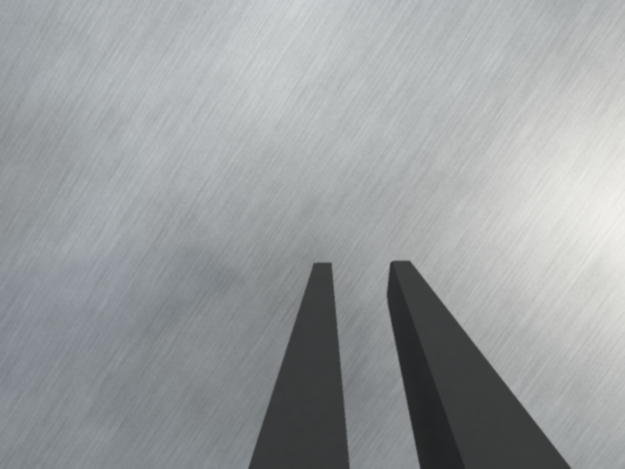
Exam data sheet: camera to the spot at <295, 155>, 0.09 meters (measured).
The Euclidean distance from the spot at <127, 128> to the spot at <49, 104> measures 0.02 meters.
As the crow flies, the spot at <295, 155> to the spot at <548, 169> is 0.06 meters.
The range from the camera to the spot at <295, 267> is 0.09 meters.
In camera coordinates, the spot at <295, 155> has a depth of 0.09 meters.
